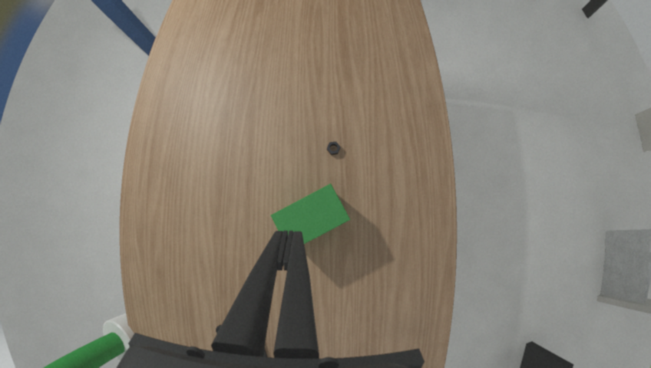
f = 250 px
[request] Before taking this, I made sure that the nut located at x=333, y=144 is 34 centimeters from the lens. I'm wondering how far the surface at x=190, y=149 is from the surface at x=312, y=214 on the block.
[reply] Roughly 23.1 centimeters
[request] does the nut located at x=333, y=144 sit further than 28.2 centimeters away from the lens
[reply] Yes
